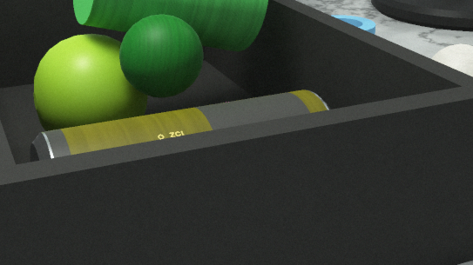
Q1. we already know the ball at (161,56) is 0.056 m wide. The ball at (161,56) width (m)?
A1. 0.056 m

